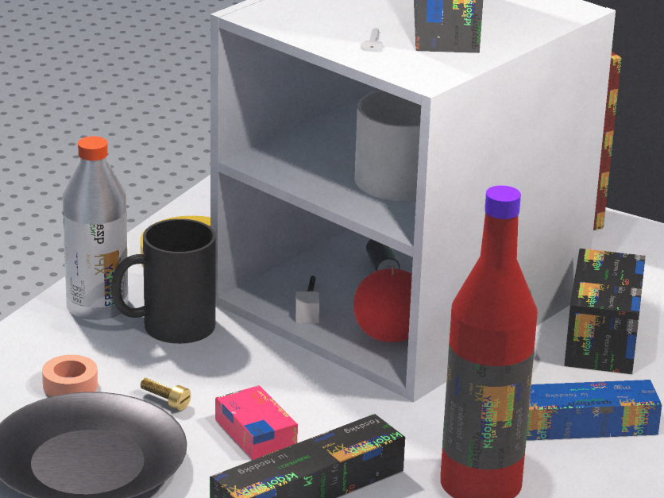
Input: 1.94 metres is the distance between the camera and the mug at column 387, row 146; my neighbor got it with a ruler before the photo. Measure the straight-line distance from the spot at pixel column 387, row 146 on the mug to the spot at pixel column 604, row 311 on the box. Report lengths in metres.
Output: Roughly 0.26 metres
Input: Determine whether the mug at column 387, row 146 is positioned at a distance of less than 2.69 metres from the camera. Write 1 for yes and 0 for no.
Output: 1
